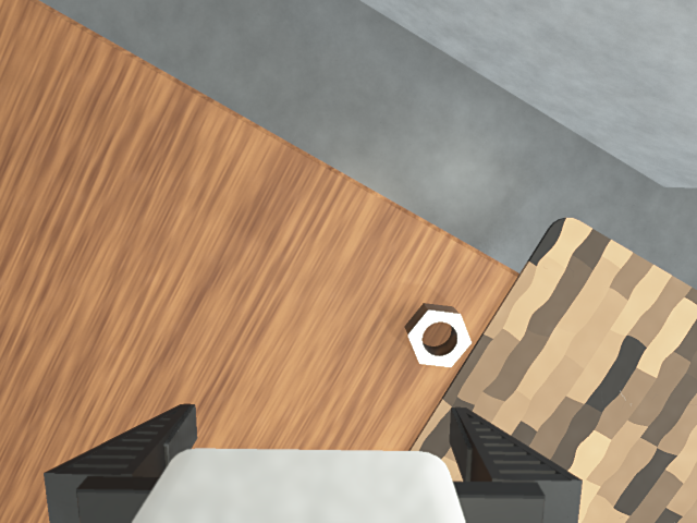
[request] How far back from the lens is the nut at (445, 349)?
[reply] The depth is 23cm.
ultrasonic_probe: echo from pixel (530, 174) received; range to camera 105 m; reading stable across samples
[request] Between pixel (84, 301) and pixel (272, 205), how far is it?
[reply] Around 10cm, point to point.
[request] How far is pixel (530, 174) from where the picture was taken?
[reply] It looks closer to 105cm, so I'd double-check that 105 m.
